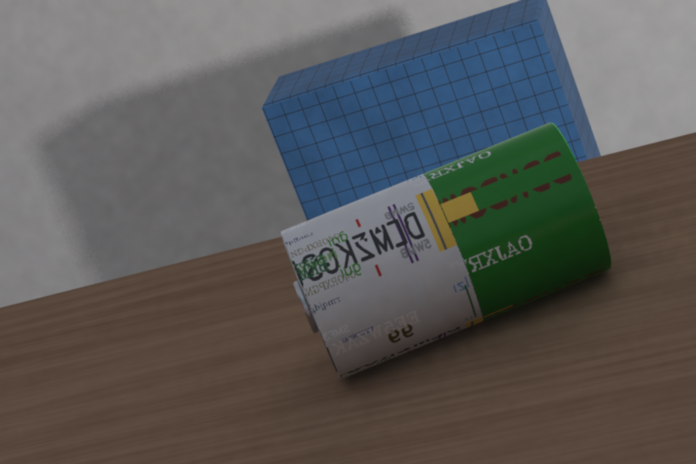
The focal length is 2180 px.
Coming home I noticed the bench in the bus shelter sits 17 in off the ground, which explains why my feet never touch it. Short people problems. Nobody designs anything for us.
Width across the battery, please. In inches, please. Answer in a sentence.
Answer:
The battery measures 1.3 in across.
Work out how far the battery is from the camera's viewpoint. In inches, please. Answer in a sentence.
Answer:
The depth of the battery is 17.2 in.
